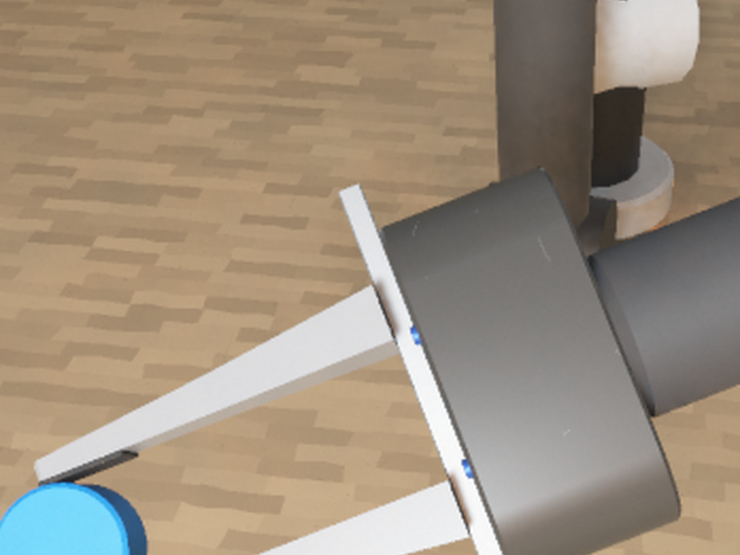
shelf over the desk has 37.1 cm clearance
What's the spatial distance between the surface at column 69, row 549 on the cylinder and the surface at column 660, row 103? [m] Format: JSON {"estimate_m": 1.02}
